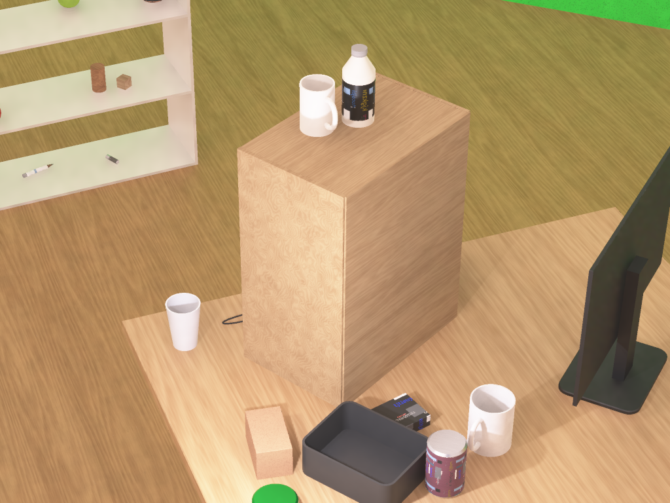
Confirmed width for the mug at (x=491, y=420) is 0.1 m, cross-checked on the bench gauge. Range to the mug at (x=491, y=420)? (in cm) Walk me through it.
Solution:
Physical size = 10.0 cm (given)
Opposite edges: (468, 418), (513, 422)
Apparent size = √((513 − 468)² + (422 − 418)²) = 45 px
Focal length ≈ 1620 px
Distance from the camera = focal length × physical size ÷ apparent size = 1620 × 10.0 ÷ 45 = 360.0 cm
